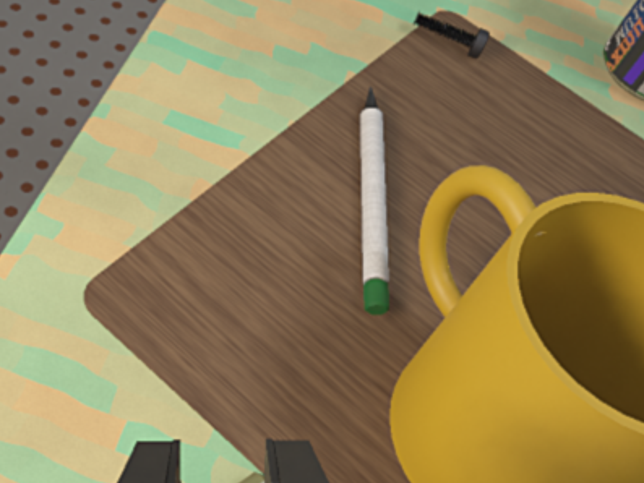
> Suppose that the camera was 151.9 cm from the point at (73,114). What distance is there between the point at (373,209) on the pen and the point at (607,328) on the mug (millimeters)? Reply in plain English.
106 millimeters
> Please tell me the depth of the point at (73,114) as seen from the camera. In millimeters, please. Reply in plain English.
The depth is 1519 millimeters.
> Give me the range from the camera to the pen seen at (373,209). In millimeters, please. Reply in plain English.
The camera is 366 millimeters from the pen seen at (373,209).
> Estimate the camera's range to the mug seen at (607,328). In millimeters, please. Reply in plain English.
Depth: 316 millimeters.
